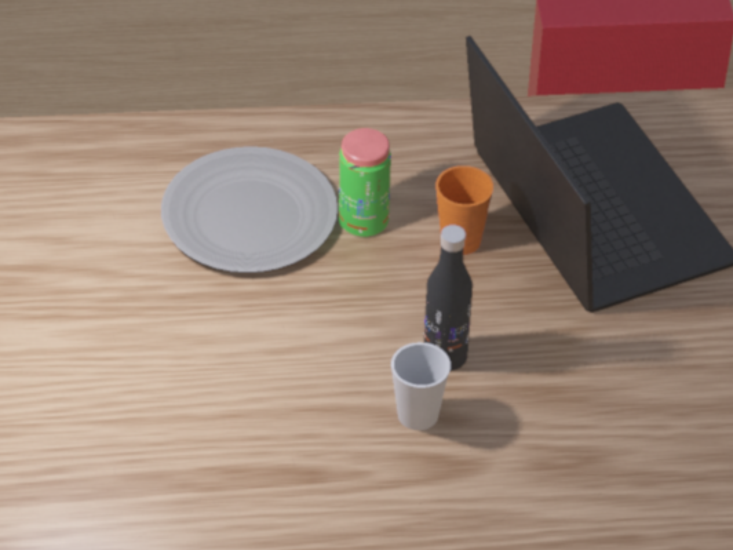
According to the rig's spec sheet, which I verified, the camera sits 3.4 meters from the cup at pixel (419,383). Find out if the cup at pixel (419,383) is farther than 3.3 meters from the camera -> Yes.
